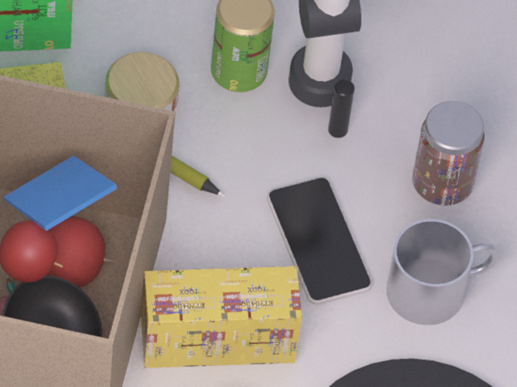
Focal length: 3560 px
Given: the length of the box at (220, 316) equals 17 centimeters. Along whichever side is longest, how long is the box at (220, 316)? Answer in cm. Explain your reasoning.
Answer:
Physical size ≈ 17.0 cm, as given
There's nothing to calculate: the length is 17.0 cm.
